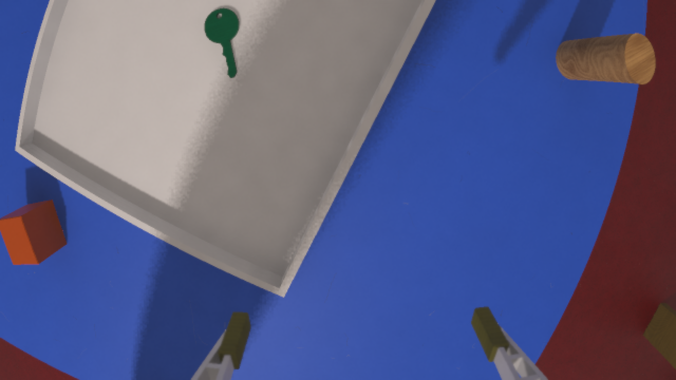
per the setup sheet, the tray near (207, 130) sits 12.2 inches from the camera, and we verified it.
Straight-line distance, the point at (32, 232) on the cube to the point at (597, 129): 25.5 inches.
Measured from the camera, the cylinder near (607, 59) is 8.4 inches away.
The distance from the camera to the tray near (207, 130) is 12.2 inches.
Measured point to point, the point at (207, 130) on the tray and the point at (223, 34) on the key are 3.6 inches apart.
